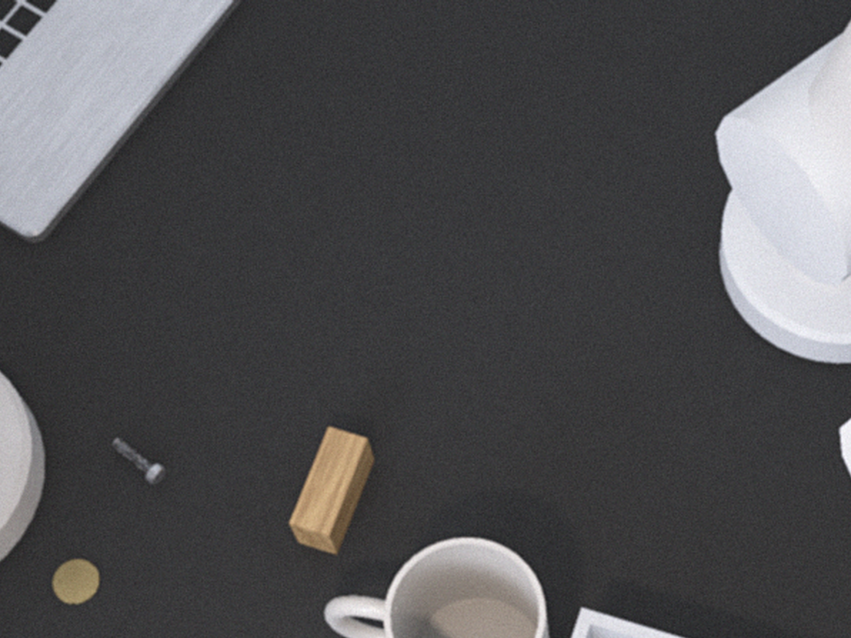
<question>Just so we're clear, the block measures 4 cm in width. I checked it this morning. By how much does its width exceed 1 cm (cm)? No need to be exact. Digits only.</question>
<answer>3</answer>
